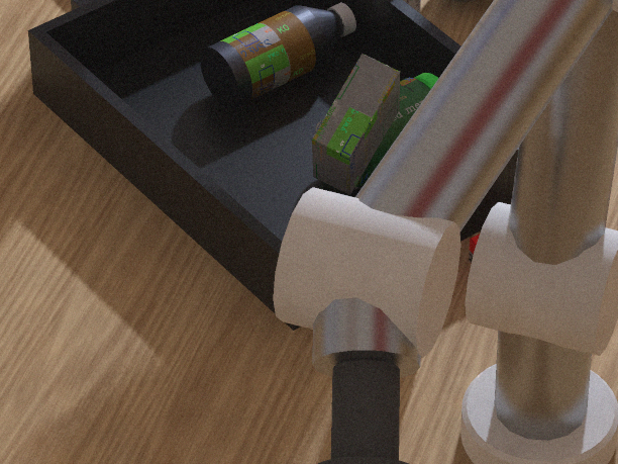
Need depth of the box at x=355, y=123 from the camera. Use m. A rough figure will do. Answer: 2.7m
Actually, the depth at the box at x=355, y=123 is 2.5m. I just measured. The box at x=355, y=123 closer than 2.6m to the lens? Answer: Yep
